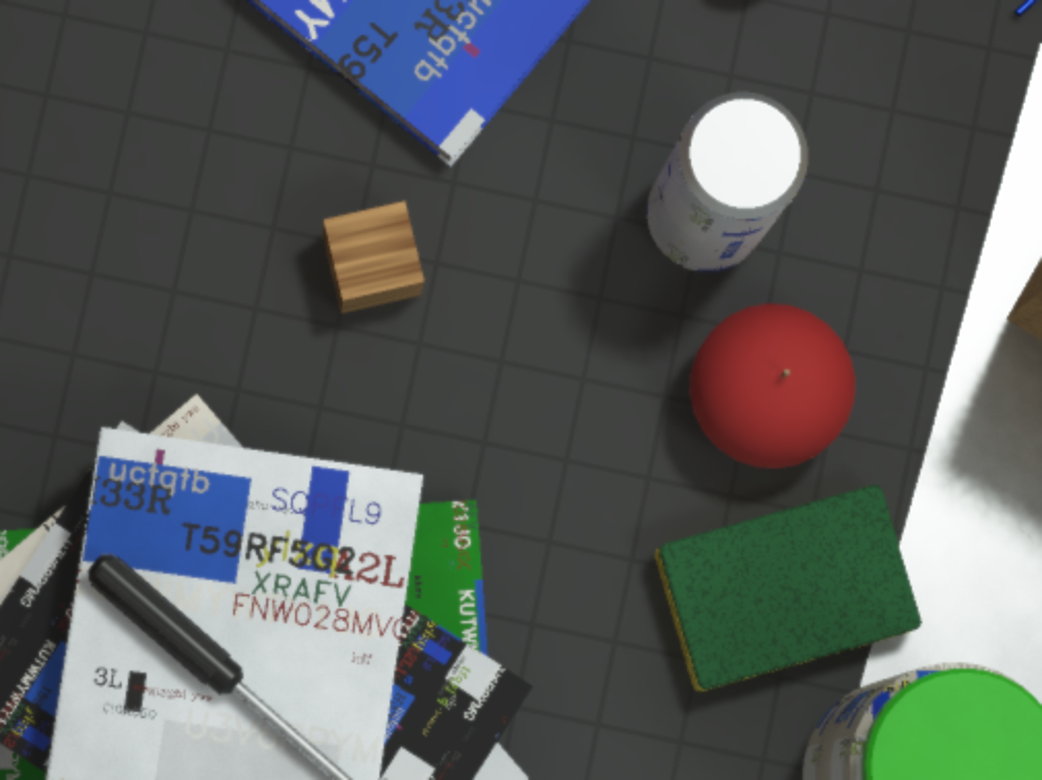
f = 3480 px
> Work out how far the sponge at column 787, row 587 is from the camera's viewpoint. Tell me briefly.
About 1.51 meters.
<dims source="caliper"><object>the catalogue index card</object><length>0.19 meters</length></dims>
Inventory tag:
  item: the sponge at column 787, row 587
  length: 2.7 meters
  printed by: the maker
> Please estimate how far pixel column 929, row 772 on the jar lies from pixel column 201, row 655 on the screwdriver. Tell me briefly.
I get 0.3 meters.
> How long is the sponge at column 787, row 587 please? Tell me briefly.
I think there's been a mix-up: it looks like 0.1 meters, not 2.7 meters.
